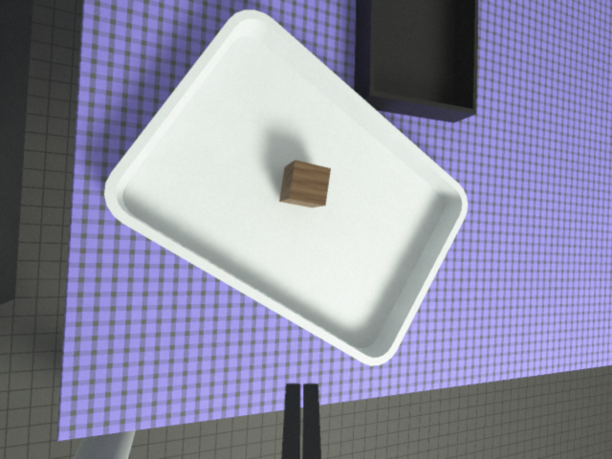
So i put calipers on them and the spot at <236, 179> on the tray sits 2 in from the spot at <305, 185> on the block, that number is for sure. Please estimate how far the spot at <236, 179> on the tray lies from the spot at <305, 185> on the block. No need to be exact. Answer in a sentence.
You said it's 2 in.
